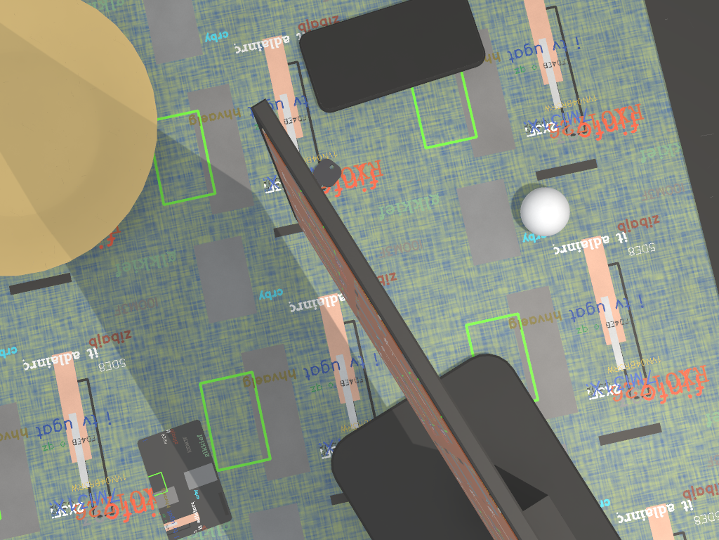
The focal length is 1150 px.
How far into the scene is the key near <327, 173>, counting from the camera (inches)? 37.6
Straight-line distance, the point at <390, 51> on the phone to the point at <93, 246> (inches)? 11.6
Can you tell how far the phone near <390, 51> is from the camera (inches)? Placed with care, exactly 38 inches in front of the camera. 38
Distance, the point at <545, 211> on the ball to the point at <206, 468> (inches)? 13.6
